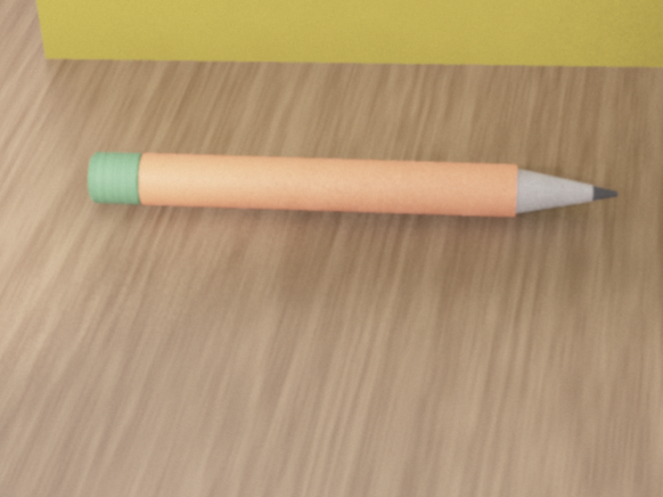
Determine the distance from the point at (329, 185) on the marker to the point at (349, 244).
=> Approx. 1.7 cm
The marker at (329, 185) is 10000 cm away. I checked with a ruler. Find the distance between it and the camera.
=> Roughly 47.8 cm. The 10000 cm figure must have the wrong number or unit.
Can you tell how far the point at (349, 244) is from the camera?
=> Approx. 47.7 cm
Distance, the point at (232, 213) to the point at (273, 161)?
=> Approx. 1.9 cm
